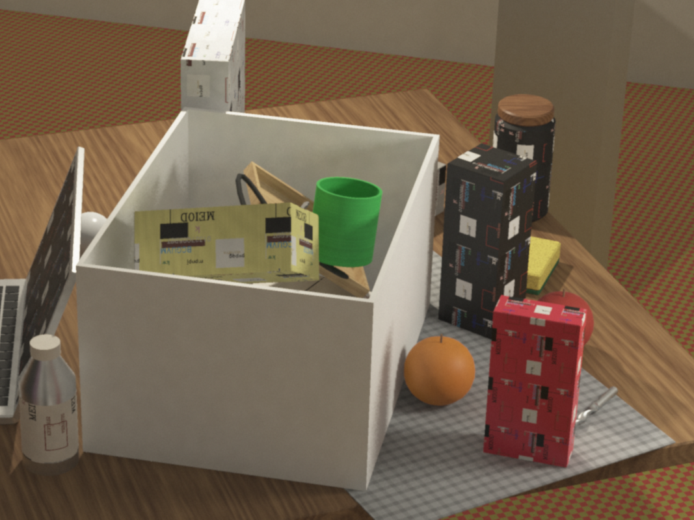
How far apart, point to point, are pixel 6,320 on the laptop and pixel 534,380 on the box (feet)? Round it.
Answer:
2 feet
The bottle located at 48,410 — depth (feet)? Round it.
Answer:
7 feet
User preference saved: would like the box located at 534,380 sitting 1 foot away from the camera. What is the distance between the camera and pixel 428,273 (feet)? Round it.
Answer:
8 feet
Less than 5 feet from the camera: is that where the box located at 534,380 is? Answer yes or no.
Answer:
no
